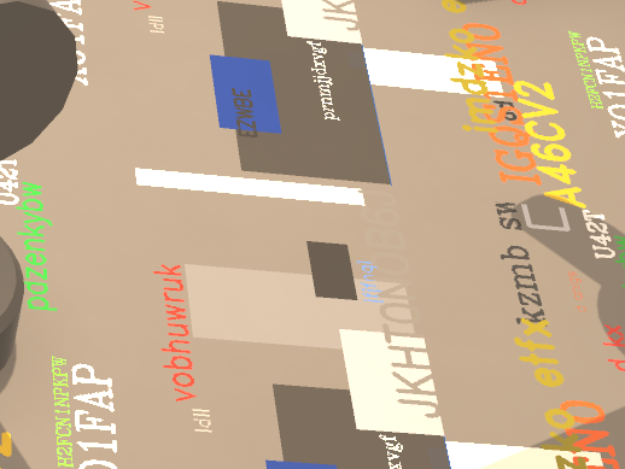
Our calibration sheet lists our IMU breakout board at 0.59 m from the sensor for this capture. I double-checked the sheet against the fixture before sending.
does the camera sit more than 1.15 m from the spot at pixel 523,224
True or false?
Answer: True
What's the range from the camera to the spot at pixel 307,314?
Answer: Somewhere near 1.27 m.
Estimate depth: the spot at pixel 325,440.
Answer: Around 1.2 m.
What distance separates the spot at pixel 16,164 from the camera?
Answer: The camera is 1.31 m from the spot at pixel 16,164.
